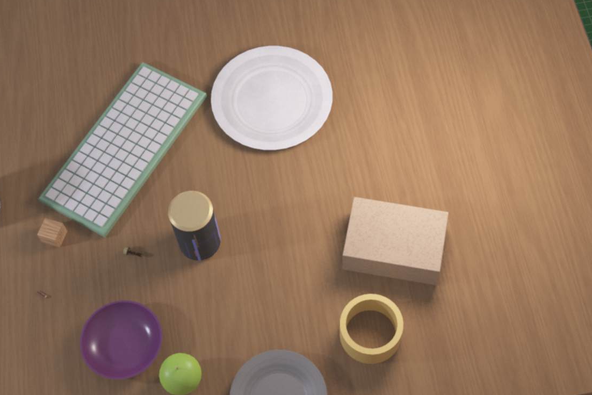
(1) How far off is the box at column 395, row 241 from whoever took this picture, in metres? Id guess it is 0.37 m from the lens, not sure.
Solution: 1.49 m
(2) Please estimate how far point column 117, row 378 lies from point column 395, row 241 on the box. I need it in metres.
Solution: 0.46 m
